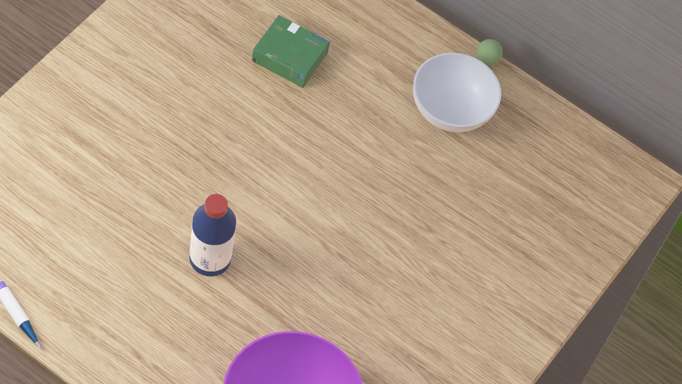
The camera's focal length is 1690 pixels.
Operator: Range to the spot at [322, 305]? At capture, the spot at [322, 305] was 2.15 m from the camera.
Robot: 2.15 m
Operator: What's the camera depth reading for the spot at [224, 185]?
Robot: 2.22 m
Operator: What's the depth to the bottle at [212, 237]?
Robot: 2.07 m
